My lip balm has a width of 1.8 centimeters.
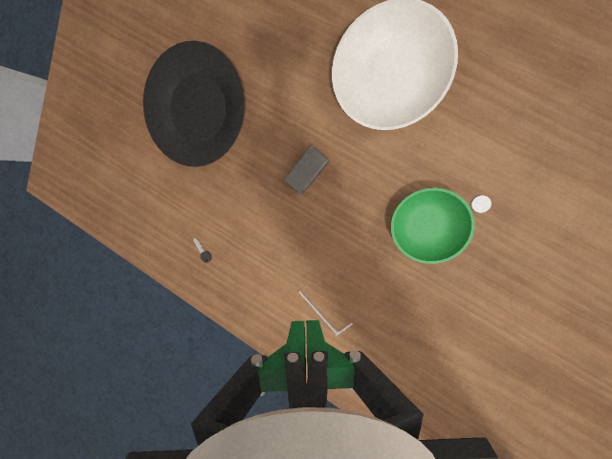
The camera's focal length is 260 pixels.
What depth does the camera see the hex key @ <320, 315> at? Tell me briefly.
About 37.6 centimeters.

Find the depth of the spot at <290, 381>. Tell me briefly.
Its depth is about 9.9 centimeters.

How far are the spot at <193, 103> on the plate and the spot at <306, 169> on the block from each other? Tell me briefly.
Around 19.3 centimeters, point to point.

